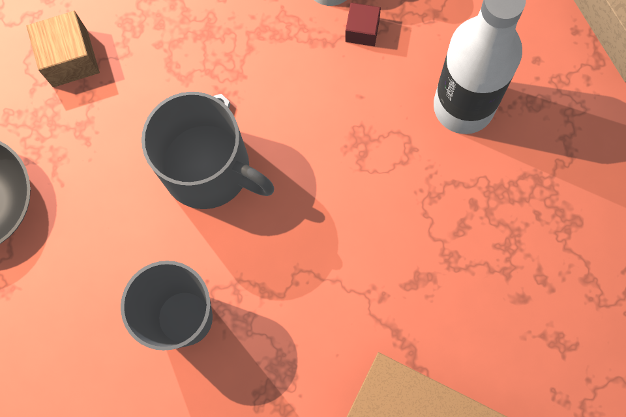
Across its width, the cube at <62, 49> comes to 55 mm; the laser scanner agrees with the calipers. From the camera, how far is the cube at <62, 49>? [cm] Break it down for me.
Real size = 5.5 cm (from the question)
Edge pixels: (35, 57), (90, 40)
Size in pixels = sqrt((90 - 35)^2 + (57 - 40)^2) = 58 px
Focal length: about 940 px
Distance = focal length * real size / size in pixels = 940 * 5.5 / 58 = 89.1 cm
